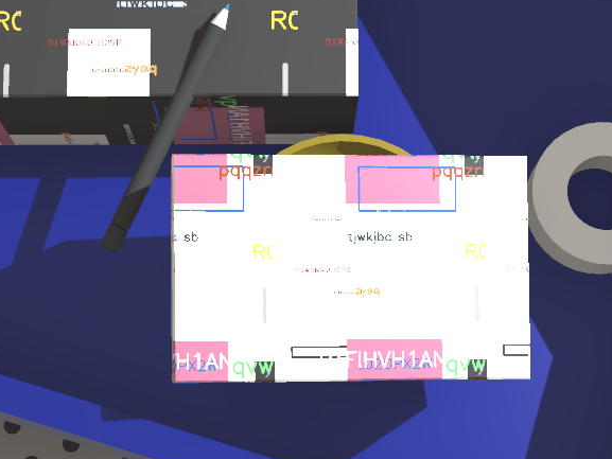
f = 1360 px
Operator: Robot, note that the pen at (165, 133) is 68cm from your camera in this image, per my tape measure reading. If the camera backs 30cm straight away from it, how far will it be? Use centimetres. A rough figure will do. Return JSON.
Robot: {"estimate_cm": 98}
